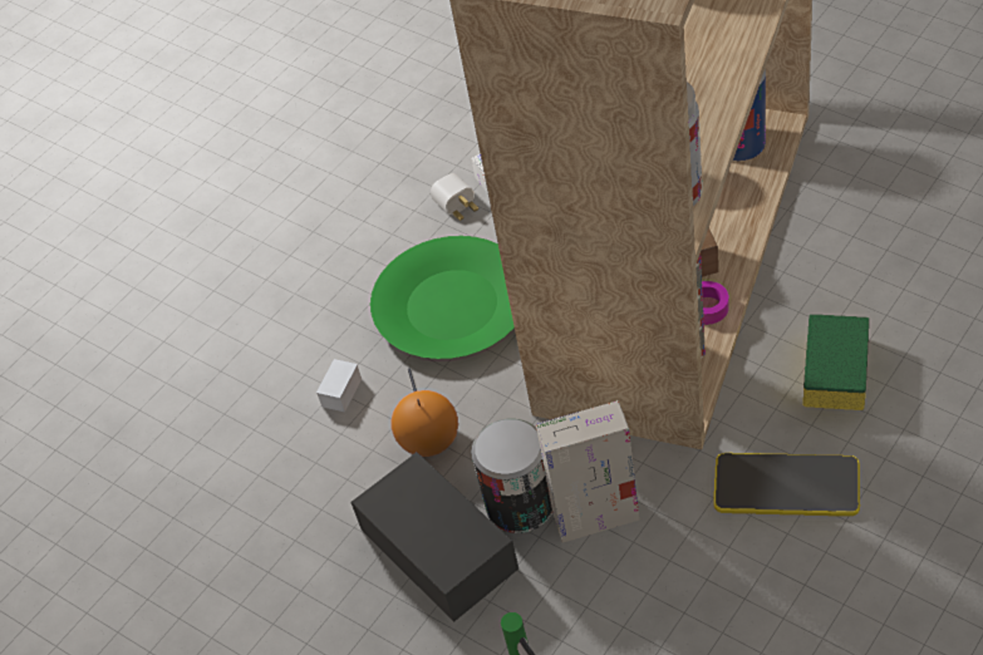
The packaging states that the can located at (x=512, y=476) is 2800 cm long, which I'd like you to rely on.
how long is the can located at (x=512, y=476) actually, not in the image 2800 cm can't be right. It looks like about 12 cm.
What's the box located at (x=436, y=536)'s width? 10 cm
